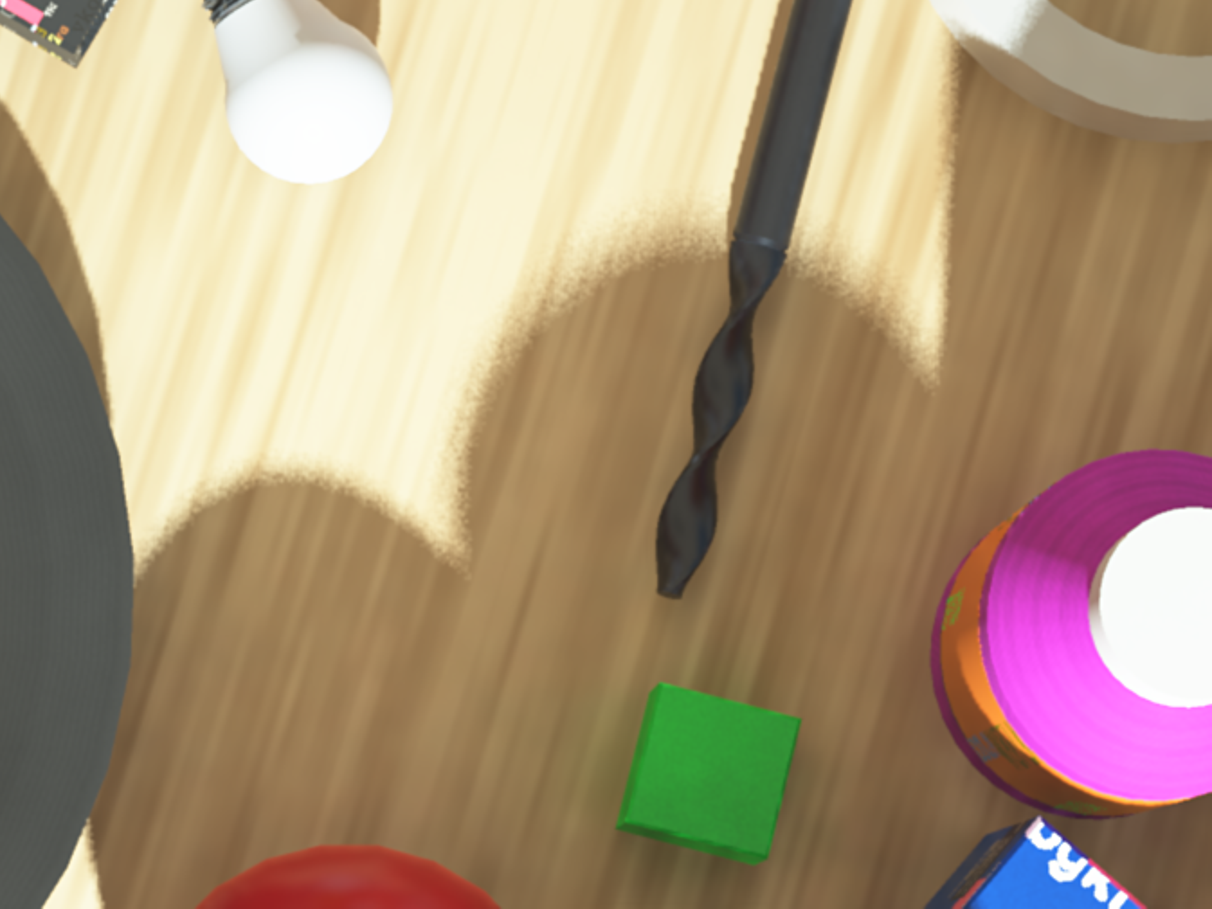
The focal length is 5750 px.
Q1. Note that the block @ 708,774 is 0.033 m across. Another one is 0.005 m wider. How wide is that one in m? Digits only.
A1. 0.038

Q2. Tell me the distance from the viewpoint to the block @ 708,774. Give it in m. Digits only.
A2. 1.257

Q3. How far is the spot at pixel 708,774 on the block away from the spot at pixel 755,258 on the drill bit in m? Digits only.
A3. 0.122

